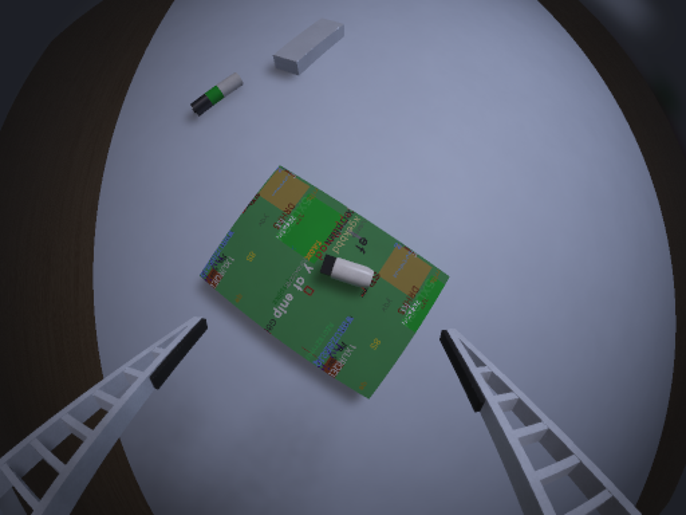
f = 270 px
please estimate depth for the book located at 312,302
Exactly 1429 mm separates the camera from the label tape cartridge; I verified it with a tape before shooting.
approx. 218 mm
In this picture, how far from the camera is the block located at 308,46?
approx. 263 mm
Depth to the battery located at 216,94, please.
approx. 260 mm
